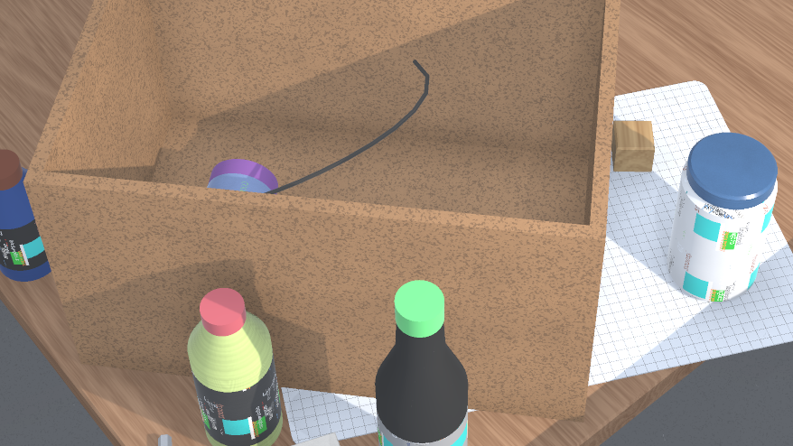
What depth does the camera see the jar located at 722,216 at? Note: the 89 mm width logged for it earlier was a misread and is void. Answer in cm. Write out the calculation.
Actual span: about 6.7 cm
Edge pixels: (676, 205), (767, 228)
Apparent span = sqrt((767 - 676)^2 + (228 - 205)^2) = 94 px
Focal length: about 1550 px
Distance = focal length * actual span / apparent span = 1550 * 6.7 / 94 = 110.5 cm
